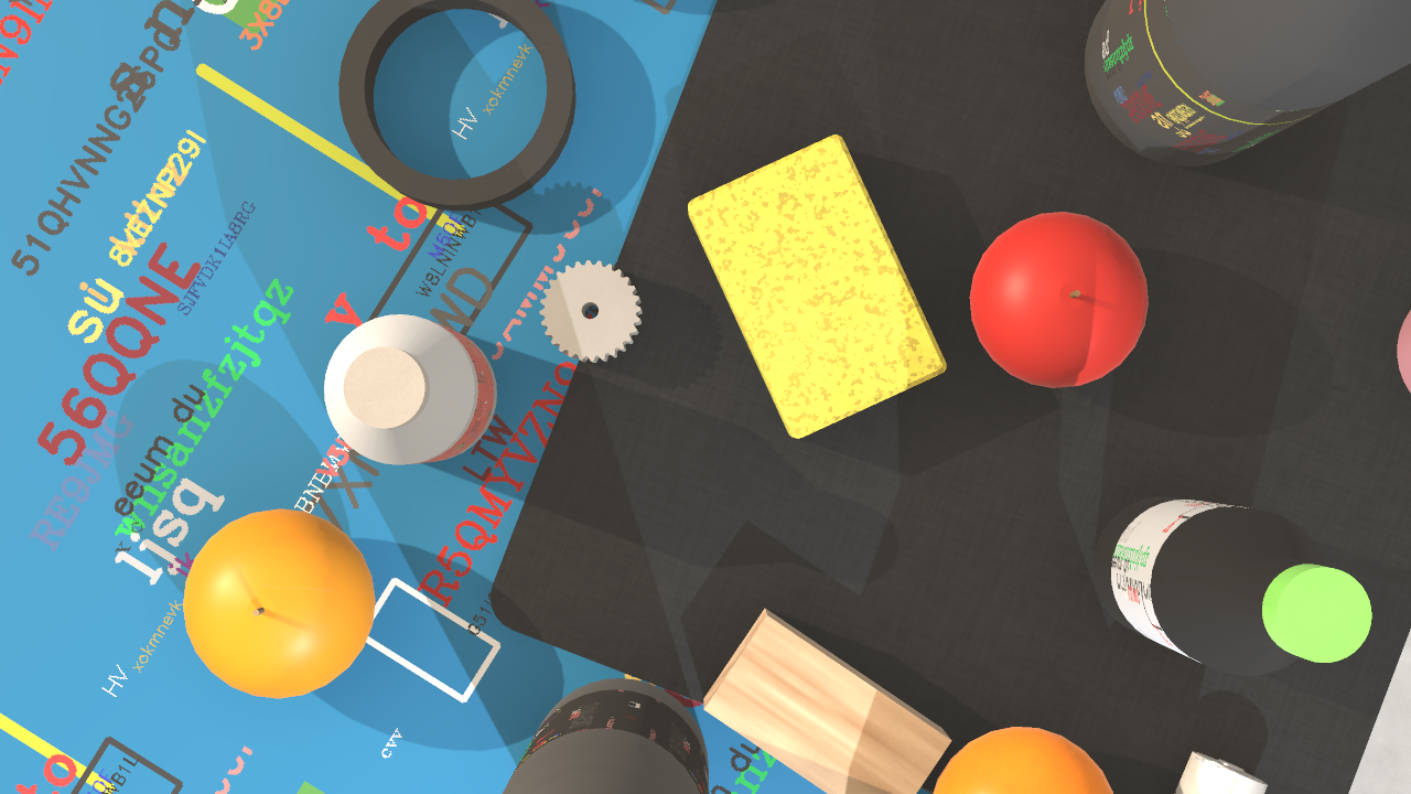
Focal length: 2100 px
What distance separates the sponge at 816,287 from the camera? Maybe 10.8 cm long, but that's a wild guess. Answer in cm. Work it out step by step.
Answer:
Physical size ≈ 10.7 cm
Opposite edges: (761, 167), (870, 405)
Size in pixels = √((870 − 761)² + (405 − 167)²) = 262 px
Distance = focal length × physical size ÷ size in pixels = 2100 × 10.7 ÷ 262 = 85.8 cm
